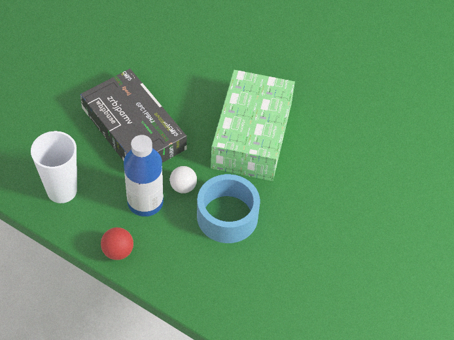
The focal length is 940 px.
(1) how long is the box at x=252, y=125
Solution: Approximately 17 centimetres.
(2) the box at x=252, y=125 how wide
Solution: Approximately 10 centimetres.
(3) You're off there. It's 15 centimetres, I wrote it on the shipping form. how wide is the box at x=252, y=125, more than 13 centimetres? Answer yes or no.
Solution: Yes.
